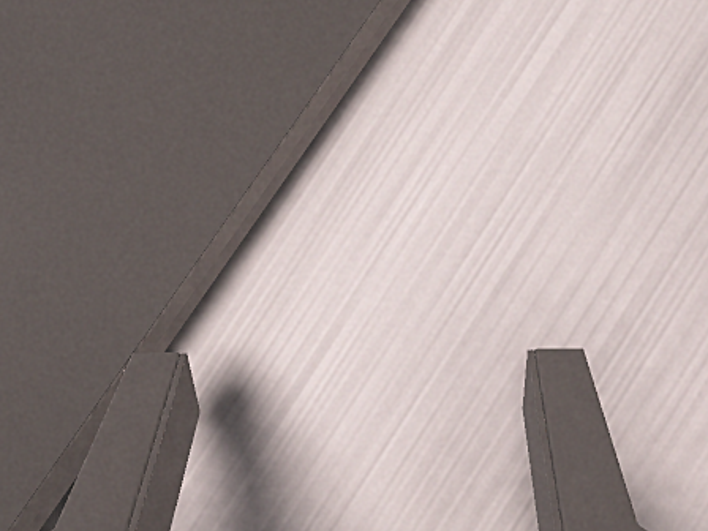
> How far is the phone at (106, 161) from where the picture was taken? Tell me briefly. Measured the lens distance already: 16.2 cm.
16.2 cm, going by the figure you gave.
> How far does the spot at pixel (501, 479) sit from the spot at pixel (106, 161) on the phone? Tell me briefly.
Straight line: 8.8 cm.
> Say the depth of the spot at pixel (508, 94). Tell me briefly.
15.8 cm.
